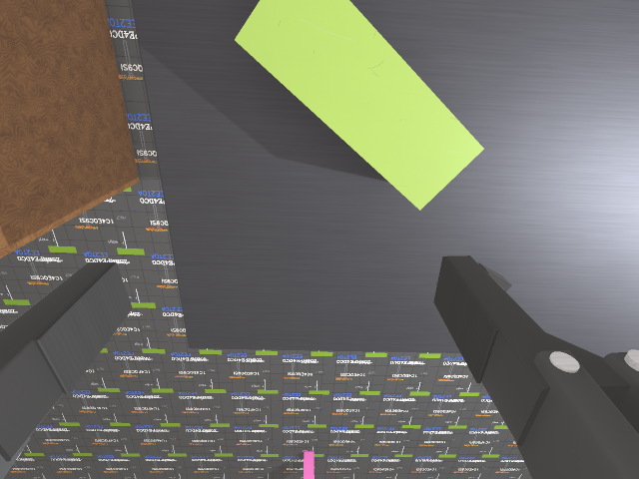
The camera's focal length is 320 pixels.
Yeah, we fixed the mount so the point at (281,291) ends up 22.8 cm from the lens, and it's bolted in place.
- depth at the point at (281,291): 22.8 cm.
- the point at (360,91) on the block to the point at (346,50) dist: 1.6 cm.
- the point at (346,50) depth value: 12.4 cm.
